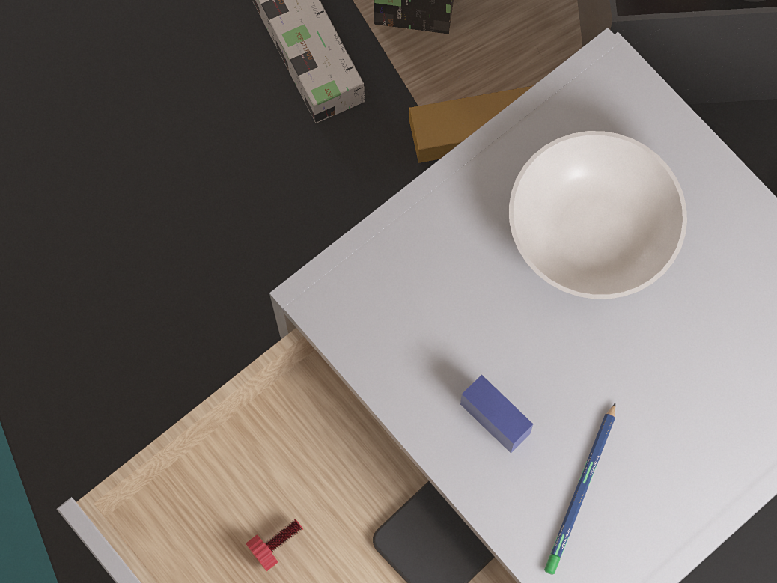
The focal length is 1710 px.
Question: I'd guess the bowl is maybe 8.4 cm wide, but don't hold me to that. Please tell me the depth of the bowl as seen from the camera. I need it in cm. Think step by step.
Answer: Actual span ≈ 11.9 cm
Opposite edges: (509, 214), (686, 214)
Span in the image = 686 - 509 = 177 px
Distance from the camera = focal length · actual span / span in the image = 1710 · 11.9 / 177 = 115.0 cm
